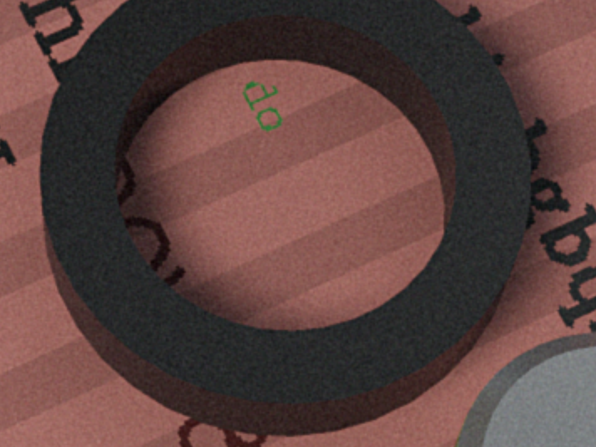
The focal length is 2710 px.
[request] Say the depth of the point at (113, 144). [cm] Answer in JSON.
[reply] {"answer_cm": 60.3}
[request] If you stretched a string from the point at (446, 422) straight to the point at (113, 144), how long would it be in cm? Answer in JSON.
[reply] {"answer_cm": 9.7}
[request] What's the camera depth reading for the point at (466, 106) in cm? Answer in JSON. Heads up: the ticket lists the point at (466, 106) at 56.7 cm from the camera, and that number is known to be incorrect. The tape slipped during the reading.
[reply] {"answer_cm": 61.1}
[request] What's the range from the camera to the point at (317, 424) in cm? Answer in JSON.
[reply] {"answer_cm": 59.9}
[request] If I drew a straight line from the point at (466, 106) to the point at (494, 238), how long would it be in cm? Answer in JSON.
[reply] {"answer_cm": 3.2}
